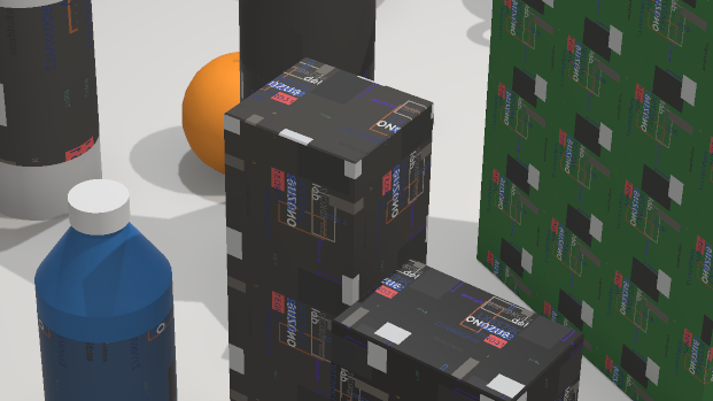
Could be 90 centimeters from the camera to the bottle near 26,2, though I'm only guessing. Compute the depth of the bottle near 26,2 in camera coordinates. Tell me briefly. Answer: The depth is 110.4 centimeters.
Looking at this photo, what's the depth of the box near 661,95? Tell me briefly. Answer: Somewhere near 95.2 centimeters.
